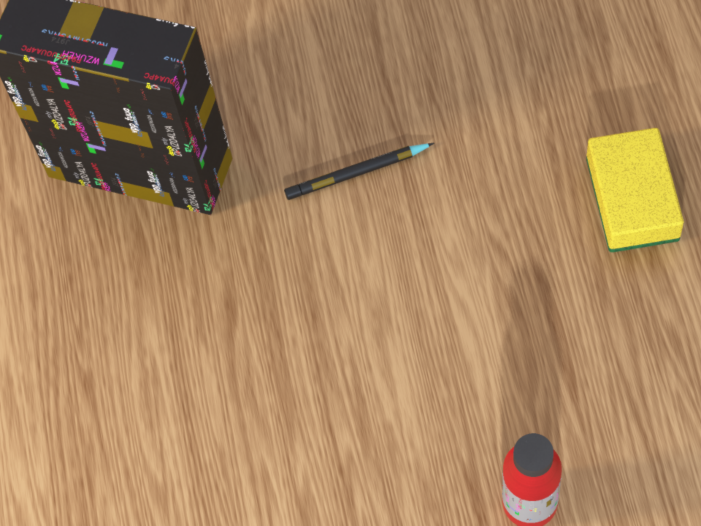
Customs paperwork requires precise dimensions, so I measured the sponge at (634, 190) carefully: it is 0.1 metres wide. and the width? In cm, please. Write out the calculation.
Actual span ≈ 10.0 cm (from the question)
Answer: 10.0 cm
